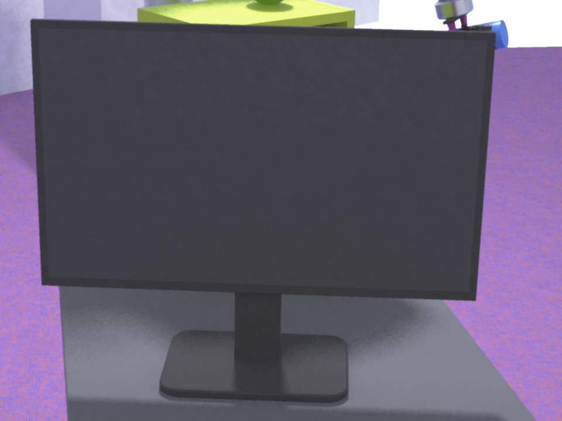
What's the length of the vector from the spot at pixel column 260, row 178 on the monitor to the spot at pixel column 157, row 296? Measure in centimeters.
Roughly 36 centimetres.
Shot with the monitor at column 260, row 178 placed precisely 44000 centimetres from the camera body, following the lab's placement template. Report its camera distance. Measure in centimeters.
Roughly 148 centimetres. The 44000 centimetres figure must have the wrong number or unit.
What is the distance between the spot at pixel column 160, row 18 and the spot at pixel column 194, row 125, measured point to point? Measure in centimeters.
Roughly 45 centimetres.
